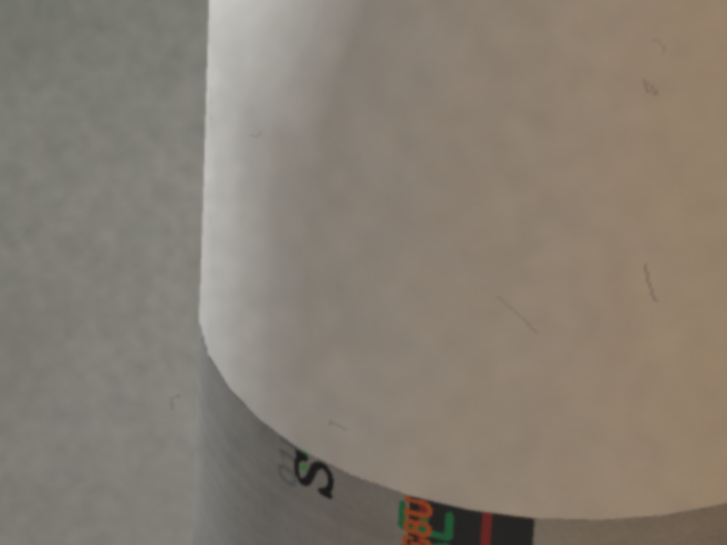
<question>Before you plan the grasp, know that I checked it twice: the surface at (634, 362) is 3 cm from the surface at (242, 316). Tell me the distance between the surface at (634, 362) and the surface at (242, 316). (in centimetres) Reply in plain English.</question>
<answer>You said it's 3 centimeters.</answer>
